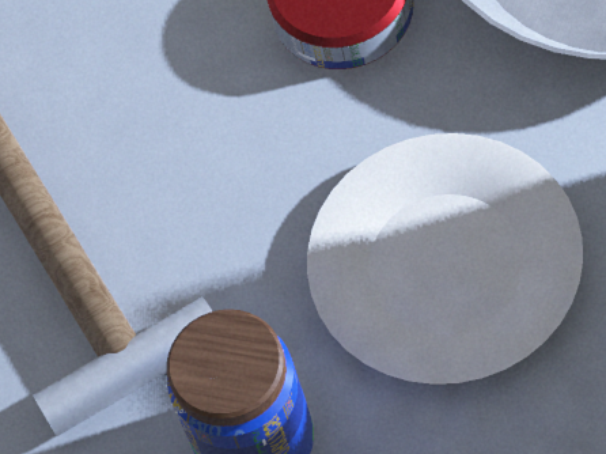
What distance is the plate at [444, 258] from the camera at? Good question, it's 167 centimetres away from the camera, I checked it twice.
167 centimetres

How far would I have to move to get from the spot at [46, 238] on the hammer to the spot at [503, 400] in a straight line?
roughly 28 centimetres

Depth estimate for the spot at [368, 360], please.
roughly 164 centimetres

